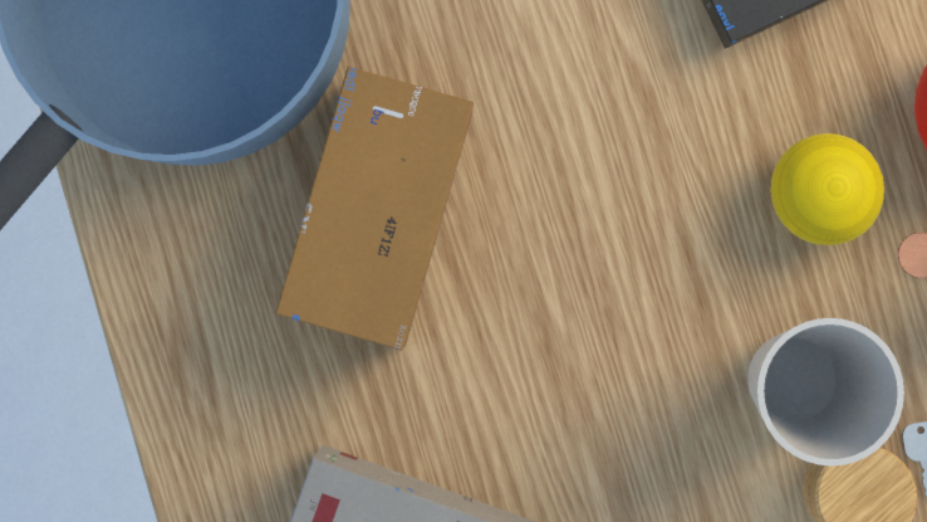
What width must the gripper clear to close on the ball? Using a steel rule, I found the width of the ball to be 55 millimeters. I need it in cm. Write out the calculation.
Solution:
True size: about 5.5 cm (as stated)
No estimate is needed, so the answer is 5.5 cm.
